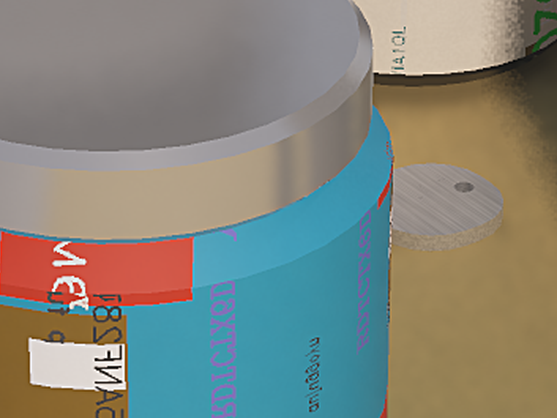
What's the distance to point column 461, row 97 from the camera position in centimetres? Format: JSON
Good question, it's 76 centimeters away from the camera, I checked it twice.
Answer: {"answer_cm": 76}
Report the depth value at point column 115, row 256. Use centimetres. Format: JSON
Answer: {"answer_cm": 50.9}
